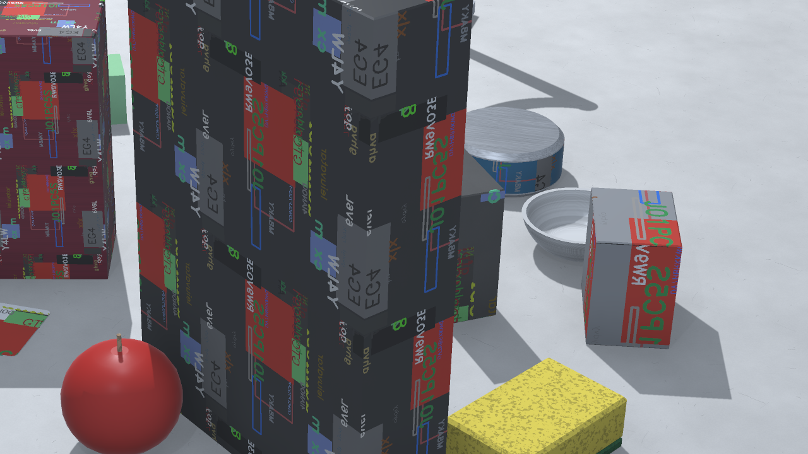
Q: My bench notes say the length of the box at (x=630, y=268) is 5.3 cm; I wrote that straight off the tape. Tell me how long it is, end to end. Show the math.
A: Physical size = 5.3 cm, as given
No estimate is needed, so the answer is 5.3 cm.
